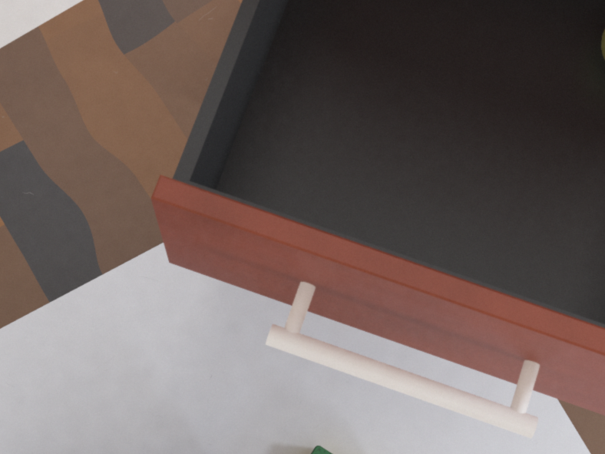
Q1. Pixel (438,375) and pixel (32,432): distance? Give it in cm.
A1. 31.6 cm

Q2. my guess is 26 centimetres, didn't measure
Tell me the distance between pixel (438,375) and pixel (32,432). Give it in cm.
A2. 31.6 cm

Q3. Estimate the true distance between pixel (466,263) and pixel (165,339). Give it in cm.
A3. 35.5 cm

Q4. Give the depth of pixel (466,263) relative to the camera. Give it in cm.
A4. 71.2 cm

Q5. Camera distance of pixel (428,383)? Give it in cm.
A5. 62.5 cm

